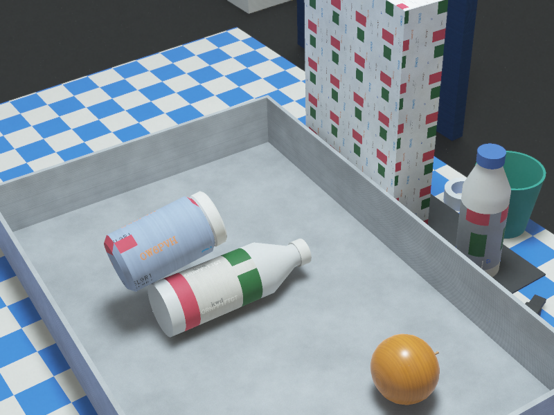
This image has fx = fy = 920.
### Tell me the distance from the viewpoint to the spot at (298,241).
104.8 centimetres.

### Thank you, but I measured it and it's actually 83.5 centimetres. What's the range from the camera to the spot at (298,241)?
83.5 centimetres.

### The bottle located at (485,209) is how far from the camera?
79.3 centimetres.

